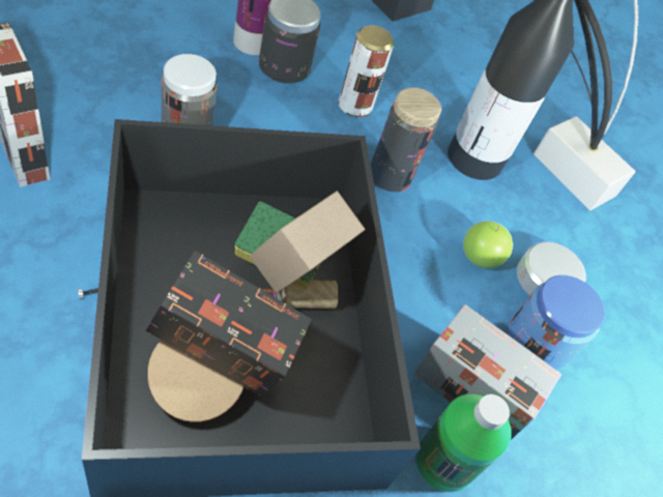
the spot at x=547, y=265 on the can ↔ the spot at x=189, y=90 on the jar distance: 51 centimeters.
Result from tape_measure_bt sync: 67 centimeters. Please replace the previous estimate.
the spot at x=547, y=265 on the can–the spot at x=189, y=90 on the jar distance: 67 centimeters.
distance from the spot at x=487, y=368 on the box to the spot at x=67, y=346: 61 centimeters.
